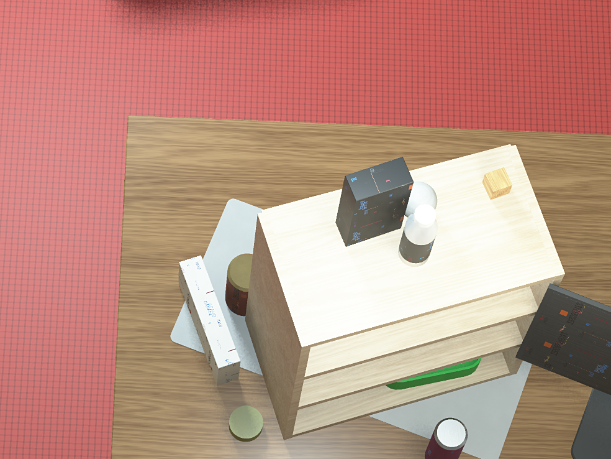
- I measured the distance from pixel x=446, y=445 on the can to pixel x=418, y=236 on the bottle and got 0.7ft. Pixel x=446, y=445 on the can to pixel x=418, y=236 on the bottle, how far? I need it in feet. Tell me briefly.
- It's 0.7ft, as stated.
